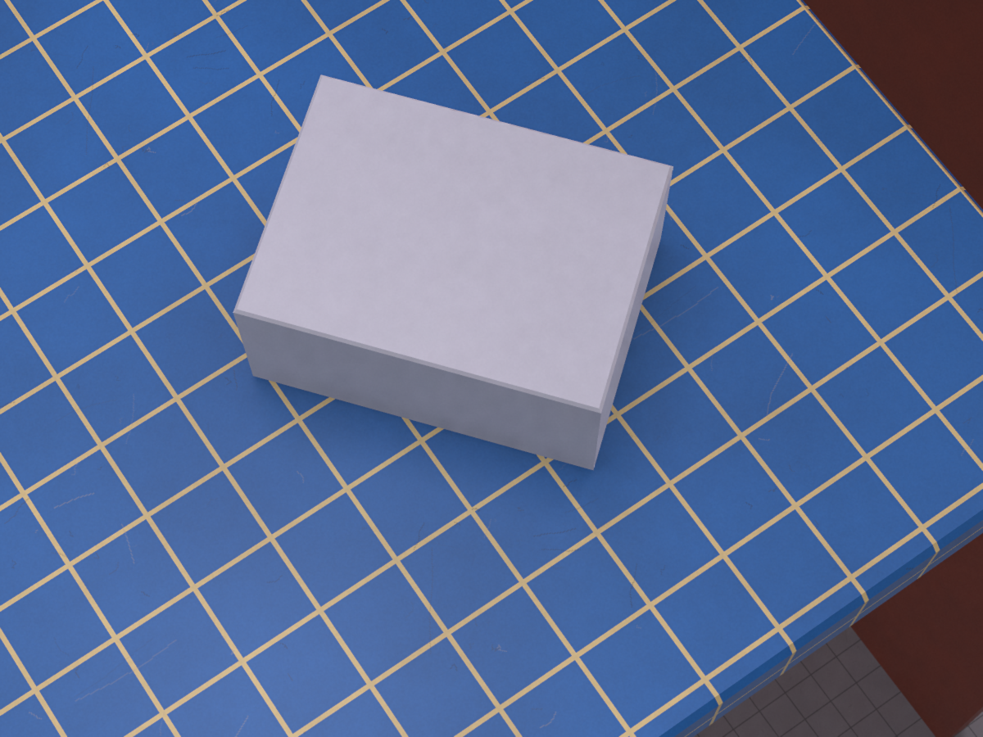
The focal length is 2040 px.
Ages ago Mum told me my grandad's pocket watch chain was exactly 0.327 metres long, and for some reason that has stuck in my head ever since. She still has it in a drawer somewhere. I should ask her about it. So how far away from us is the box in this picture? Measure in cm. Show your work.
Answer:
Physical span ≈ 9.6 cm
Opposite edges: (268, 217), (636, 319)
Apparent span = √((636 - 268)² + (319 - 217)²) = 382 px
Depth = focal length · physical span / apparent span = 2040 · 9.6 / 382 = 51.3 cm
